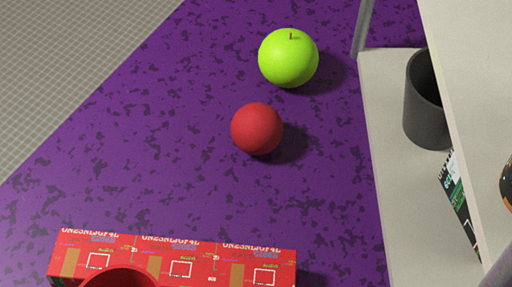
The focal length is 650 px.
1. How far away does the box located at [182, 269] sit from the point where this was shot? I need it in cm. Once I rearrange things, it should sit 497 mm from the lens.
55.3cm
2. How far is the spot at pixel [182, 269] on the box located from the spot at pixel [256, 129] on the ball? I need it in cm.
15.4cm
